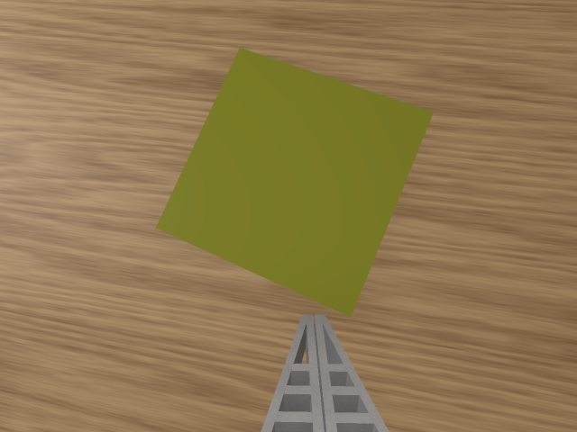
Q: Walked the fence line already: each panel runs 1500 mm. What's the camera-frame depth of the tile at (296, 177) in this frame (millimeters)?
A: 148
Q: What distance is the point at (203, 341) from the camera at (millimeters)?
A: 152
